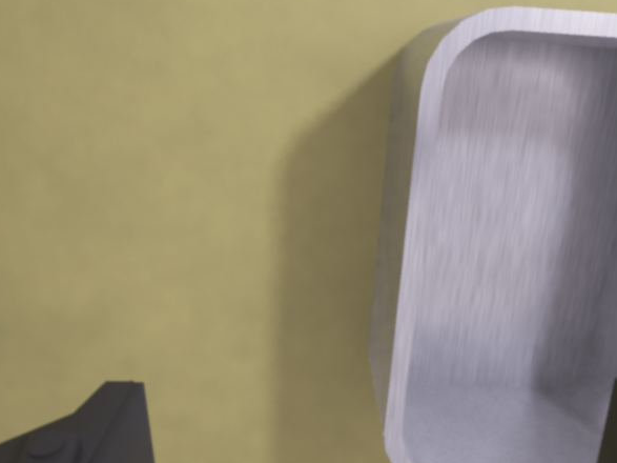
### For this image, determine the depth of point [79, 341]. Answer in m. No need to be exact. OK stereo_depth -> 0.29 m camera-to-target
0.29 m

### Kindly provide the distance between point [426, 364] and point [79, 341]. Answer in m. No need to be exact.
0.18 m

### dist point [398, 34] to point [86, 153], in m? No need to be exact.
0.15 m

